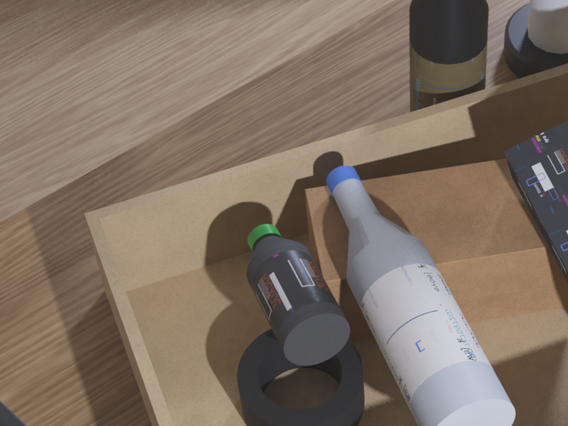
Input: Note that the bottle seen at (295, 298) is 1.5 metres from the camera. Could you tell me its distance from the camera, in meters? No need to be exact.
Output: 1.5 metres
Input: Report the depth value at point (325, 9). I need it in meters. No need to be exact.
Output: about 3.3 metres
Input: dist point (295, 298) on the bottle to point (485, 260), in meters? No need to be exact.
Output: about 0.2 metres
